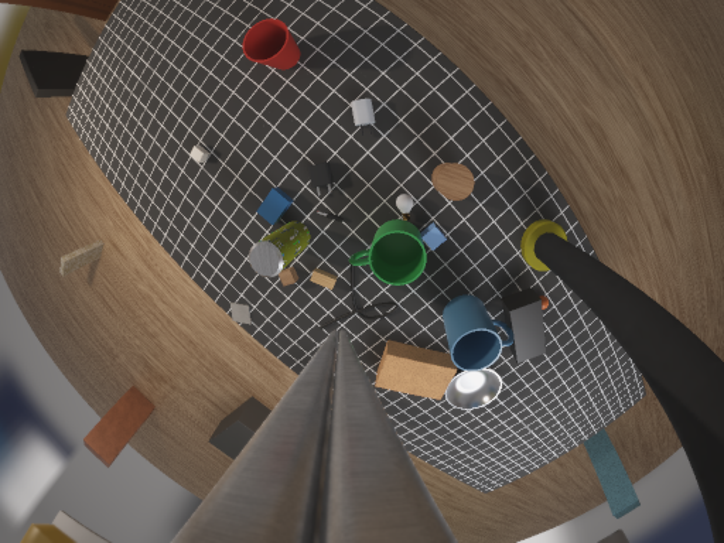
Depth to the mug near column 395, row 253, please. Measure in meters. approximately 0.49 m
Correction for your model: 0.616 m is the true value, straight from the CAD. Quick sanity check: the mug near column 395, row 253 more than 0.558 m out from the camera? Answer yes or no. yes
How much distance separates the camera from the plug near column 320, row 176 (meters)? approximately 0.556 m
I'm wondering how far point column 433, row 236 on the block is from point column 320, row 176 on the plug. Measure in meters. approximately 0.254 m
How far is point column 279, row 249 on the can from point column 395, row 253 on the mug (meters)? approximately 0.252 m
